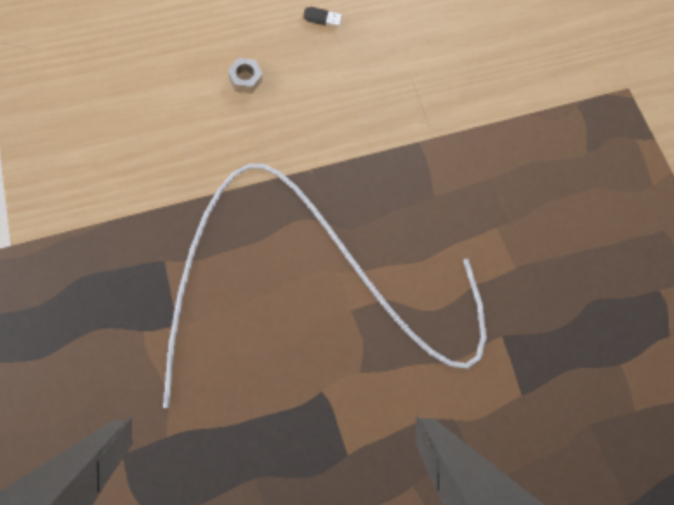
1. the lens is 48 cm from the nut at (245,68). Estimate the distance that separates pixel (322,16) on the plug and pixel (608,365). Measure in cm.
Approx. 41.4 centimeters.
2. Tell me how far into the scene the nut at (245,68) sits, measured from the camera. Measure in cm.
48 centimeters.
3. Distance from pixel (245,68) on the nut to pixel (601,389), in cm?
Approx. 42.6 centimeters.
